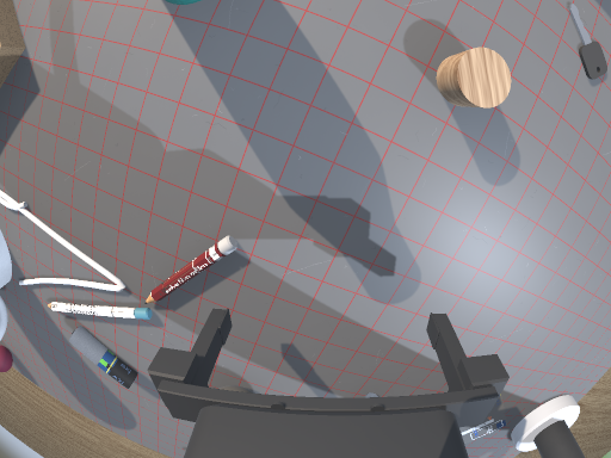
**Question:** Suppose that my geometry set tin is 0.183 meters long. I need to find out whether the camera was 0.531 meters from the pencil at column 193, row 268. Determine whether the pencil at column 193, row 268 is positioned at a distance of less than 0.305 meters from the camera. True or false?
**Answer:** true

